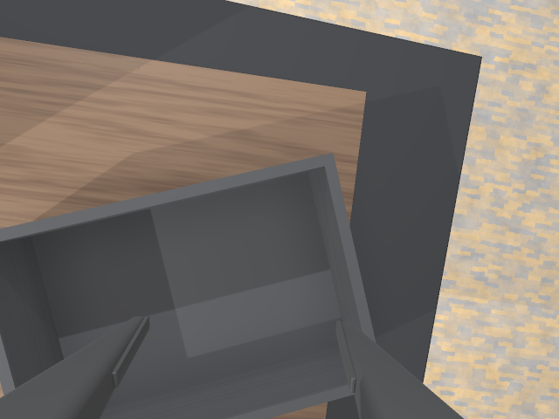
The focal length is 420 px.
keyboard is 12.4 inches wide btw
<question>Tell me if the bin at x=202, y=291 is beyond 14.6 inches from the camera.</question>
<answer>Nope.</answer>
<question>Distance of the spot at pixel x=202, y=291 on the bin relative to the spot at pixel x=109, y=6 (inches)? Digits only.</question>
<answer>8.7</answer>
